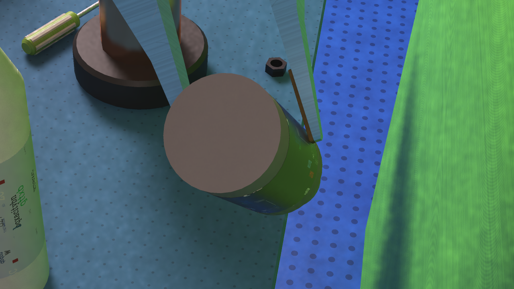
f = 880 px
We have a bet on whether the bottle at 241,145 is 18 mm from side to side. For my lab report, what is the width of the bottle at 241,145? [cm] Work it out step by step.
Distance from the camera ≈ 33.0 cm
Opposite edges: (202, 190), (283, 107)
Size in the image = √((283 − 202)² + (190 − 107)²) = 116 px
Actual size = distance from the camera × size in the image ÷ focal length = 33.0 × 116 ÷ 880 = 4.3 cm
